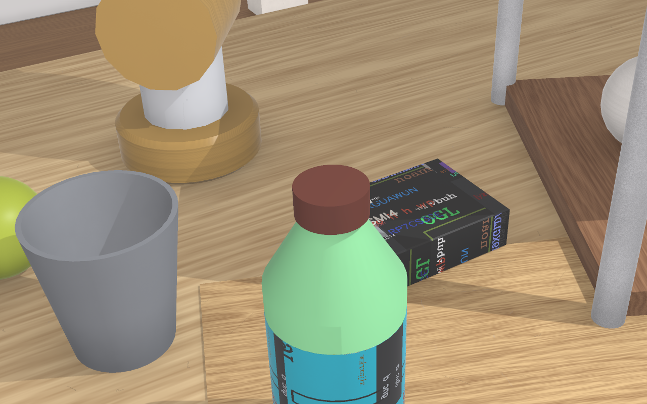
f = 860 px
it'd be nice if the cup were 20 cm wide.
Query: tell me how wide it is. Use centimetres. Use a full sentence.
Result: The width across the cup works out to 7.2 cm.
